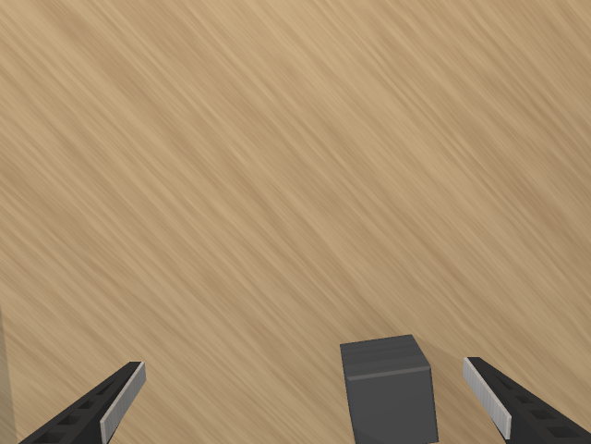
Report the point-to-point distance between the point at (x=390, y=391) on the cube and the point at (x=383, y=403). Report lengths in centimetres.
0.5 cm

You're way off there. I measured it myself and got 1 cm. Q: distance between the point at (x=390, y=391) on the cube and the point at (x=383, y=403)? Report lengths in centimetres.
1 cm

